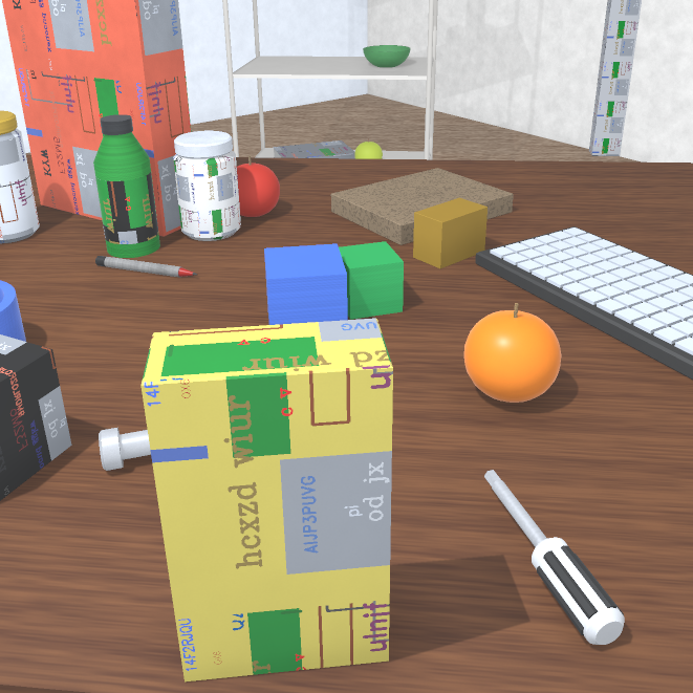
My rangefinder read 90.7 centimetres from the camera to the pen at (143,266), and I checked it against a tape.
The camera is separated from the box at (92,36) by 92.4 centimetres.
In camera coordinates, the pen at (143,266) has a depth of 90.7 centimetres.
